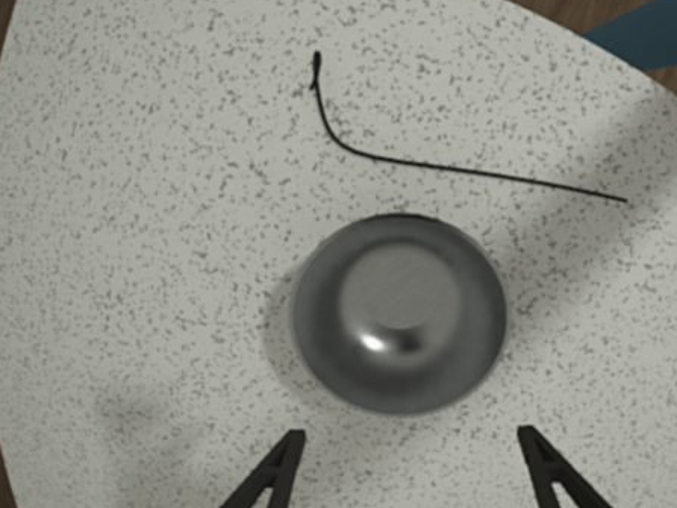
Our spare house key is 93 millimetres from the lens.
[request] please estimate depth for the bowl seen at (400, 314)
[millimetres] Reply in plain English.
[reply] About 329 millimetres.
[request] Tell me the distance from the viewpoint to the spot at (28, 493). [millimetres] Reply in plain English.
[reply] Roughly 483 millimetres from the viewpoint.
